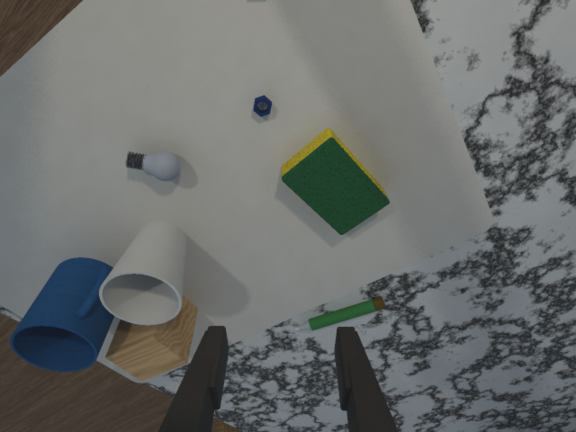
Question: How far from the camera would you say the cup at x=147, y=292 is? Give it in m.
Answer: Approximately 0.416 meters.

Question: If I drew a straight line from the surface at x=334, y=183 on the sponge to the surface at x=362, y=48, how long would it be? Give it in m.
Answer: Approximately 0.126 meters.

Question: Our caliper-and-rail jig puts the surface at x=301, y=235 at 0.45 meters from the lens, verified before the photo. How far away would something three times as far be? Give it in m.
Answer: 1.35 meters.

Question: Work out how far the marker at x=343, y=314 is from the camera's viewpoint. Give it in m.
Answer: Approximately 0.521 meters.

